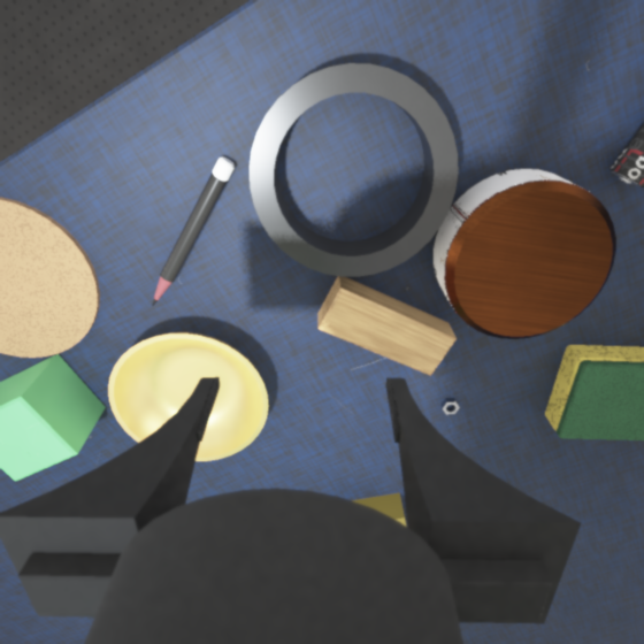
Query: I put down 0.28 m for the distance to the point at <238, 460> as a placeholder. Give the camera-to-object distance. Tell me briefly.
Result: 0.347 m.
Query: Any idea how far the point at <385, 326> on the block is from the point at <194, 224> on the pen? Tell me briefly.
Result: ~0.116 m
